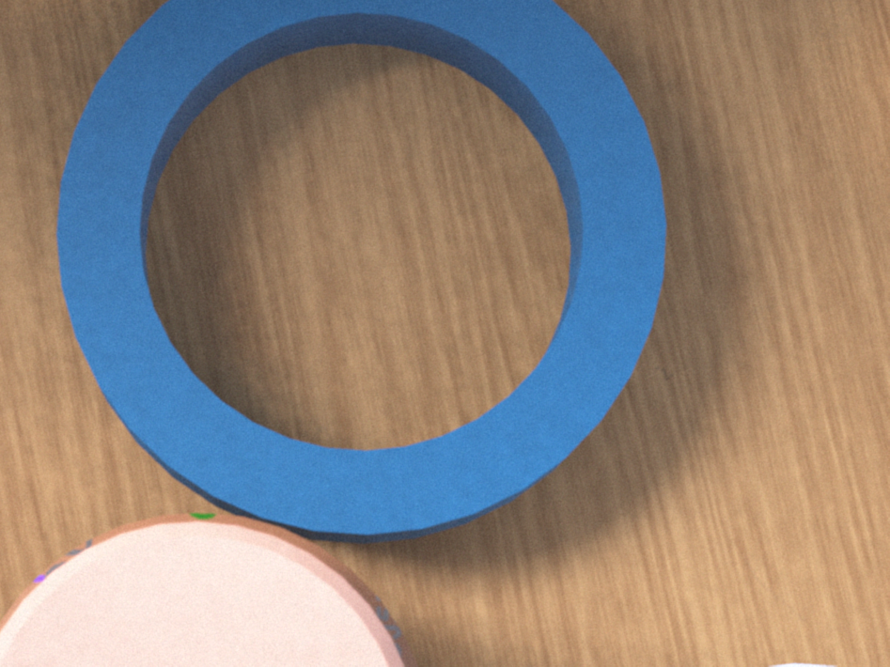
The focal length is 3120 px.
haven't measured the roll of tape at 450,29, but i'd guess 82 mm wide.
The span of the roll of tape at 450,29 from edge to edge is 105 mm.
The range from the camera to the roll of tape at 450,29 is 540 mm.
